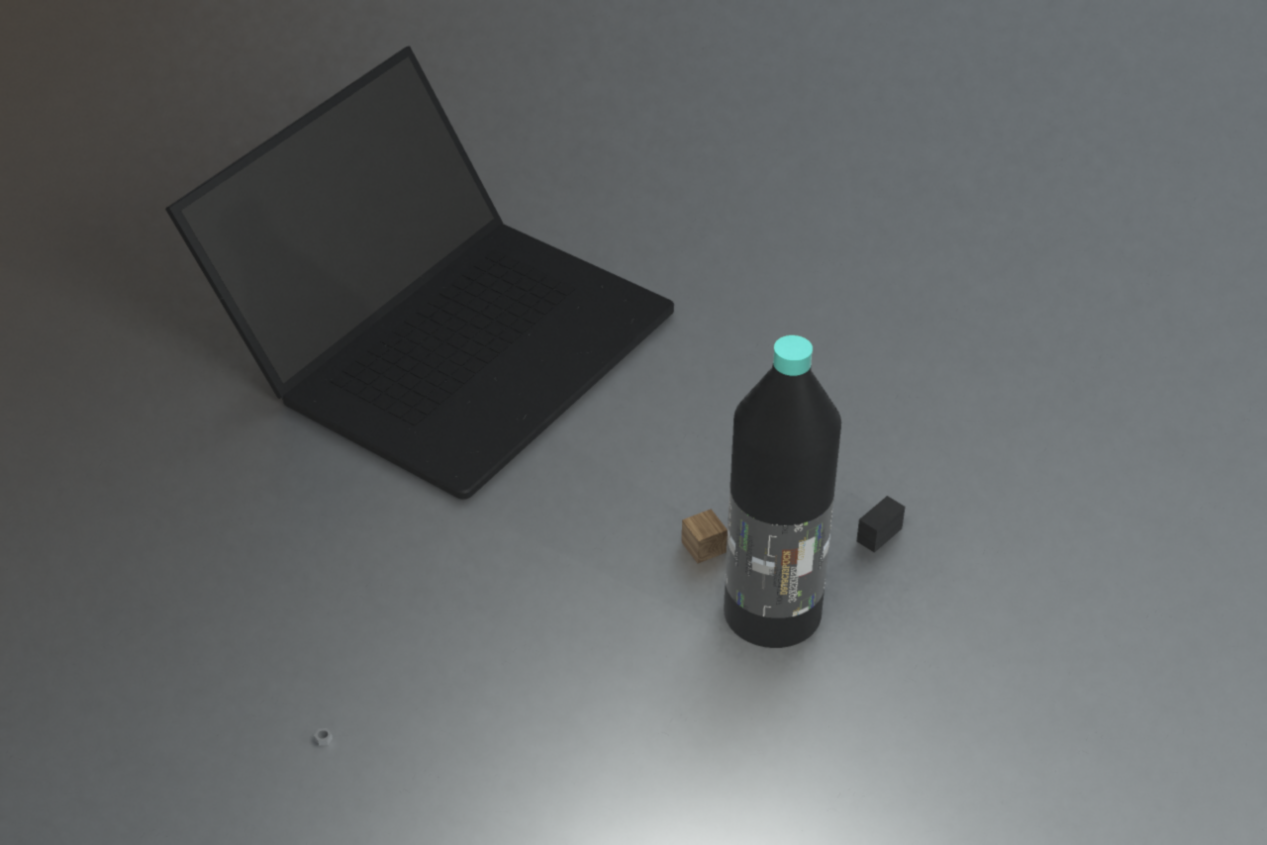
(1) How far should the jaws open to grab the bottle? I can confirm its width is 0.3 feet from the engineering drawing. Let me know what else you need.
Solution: Based on your figure, 0.3 feet.
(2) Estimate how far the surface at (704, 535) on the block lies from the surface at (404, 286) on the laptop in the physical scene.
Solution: 1.7 feet
